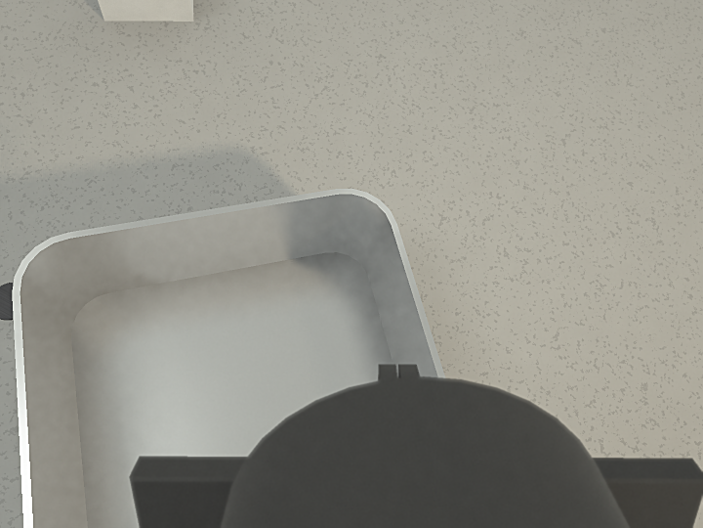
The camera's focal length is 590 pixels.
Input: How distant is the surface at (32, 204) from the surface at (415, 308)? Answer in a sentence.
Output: As the crow flies, the surface at (415, 308) to the surface at (32, 204) is 10.6 inches.
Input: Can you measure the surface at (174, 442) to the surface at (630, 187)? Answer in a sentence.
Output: As the crow flies, the surface at (174, 442) to the surface at (630, 187) is 15 inches.
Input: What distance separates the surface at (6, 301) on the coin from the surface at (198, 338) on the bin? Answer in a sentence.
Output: Measured point to point, the surface at (6, 301) on the coin and the surface at (198, 338) on the bin are 4.7 inches apart.
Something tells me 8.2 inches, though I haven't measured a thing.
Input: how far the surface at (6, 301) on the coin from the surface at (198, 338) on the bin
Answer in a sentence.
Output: In the real scene, the surface at (6, 301) on the coin and the surface at (198, 338) on the bin are separated by 4.7 inches, point to point.
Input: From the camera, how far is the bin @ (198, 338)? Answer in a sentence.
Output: The distance from the camera to the bin @ (198, 338) is 14.6 inches.
